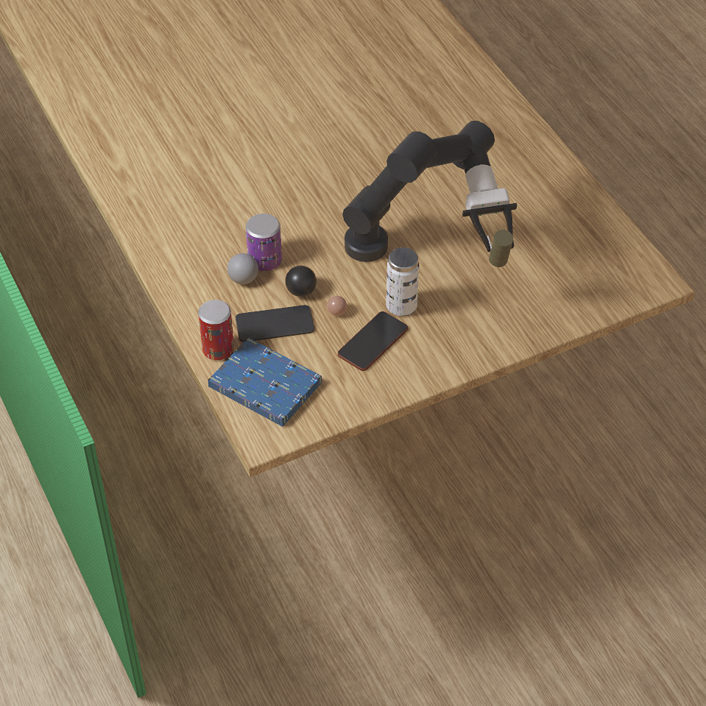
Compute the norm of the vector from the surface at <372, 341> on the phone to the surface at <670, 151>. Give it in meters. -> 1.72
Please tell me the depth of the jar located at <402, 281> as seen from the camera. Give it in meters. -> 3.19
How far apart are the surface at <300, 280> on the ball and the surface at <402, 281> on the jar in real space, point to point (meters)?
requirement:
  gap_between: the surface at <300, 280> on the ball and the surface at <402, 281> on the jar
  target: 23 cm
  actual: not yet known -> 0.22
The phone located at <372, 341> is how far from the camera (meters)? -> 3.23
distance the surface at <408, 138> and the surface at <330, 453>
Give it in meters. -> 1.02
